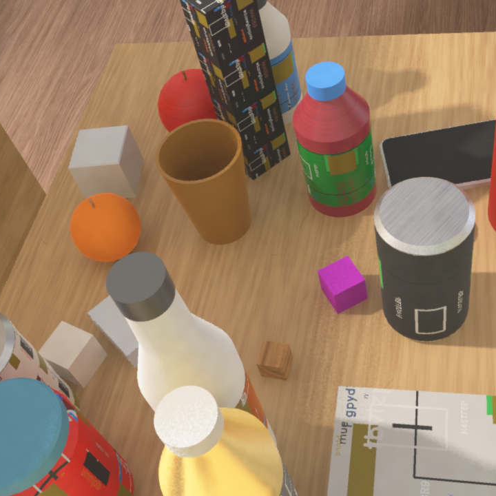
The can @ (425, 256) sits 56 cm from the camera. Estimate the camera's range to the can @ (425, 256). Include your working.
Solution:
Distance = 56.0 cm, as given
So the depth is 56.0 cm.
